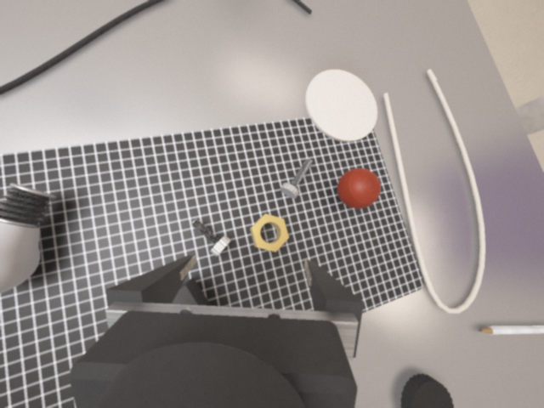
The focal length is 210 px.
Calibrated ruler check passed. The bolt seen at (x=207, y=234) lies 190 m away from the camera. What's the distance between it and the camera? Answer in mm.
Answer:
I think there's been a mix-up: it looks like 190 millimetres, not 190 m.
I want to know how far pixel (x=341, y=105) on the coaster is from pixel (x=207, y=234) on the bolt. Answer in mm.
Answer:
Approximately 217 millimetres
